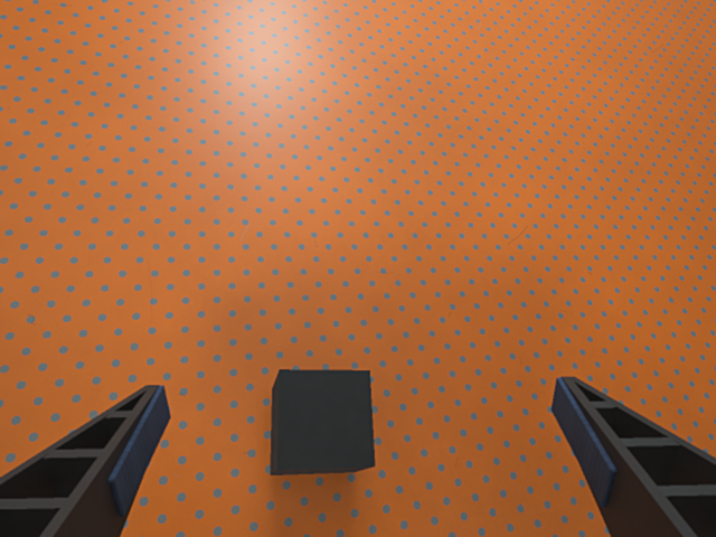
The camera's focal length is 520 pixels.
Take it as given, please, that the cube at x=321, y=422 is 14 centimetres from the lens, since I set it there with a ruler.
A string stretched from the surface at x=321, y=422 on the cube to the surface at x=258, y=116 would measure 13 centimetres.
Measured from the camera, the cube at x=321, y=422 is 14 centimetres away.
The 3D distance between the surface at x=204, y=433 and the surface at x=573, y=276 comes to 15 centimetres.
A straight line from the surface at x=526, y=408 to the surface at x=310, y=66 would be 17 centimetres long.
